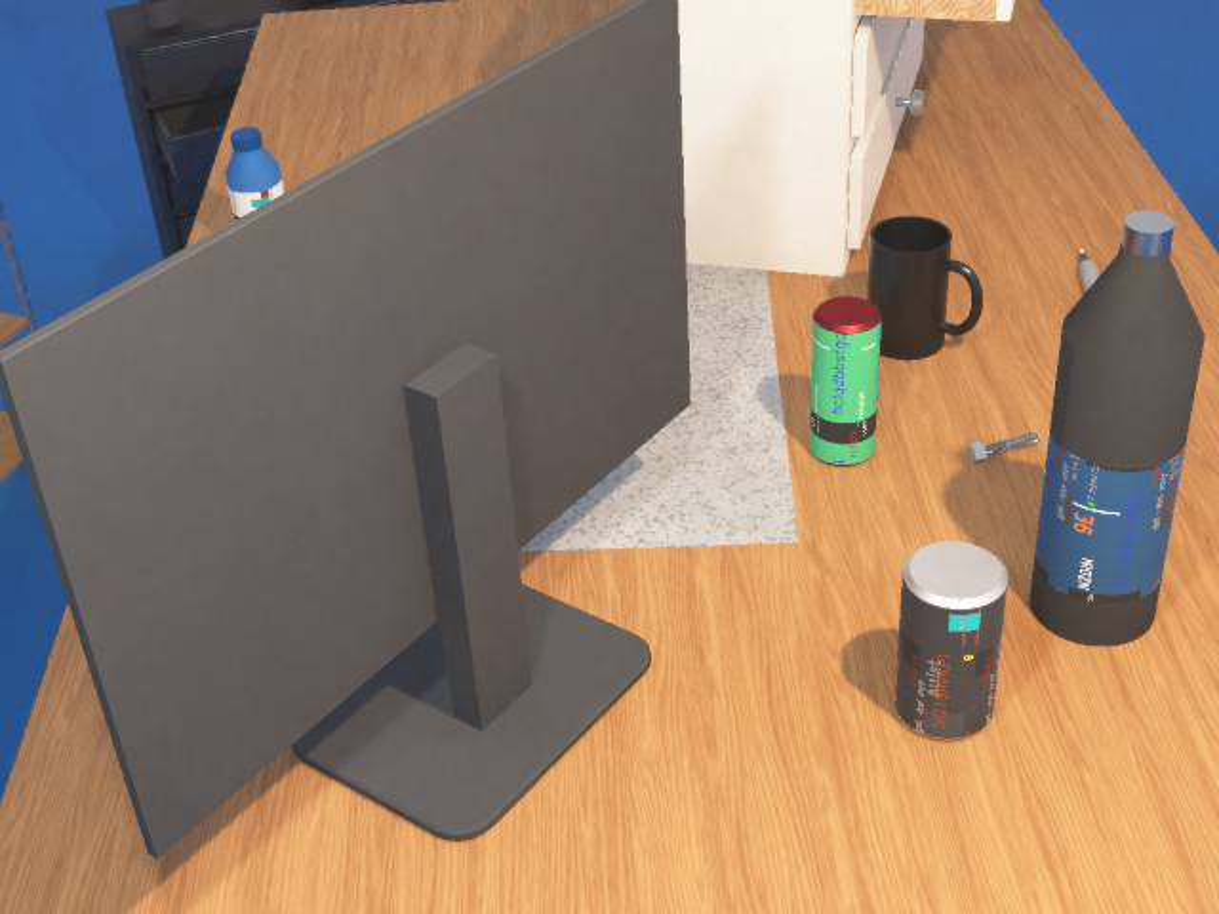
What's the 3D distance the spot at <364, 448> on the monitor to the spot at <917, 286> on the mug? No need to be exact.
25 in.
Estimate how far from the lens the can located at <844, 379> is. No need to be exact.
52 in.
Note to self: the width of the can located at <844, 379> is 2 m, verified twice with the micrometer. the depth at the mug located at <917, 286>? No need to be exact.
57 in.
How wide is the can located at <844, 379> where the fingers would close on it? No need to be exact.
About 2 in, going by the photo. Is 2 m a typo?
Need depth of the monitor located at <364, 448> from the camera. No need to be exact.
38 in.
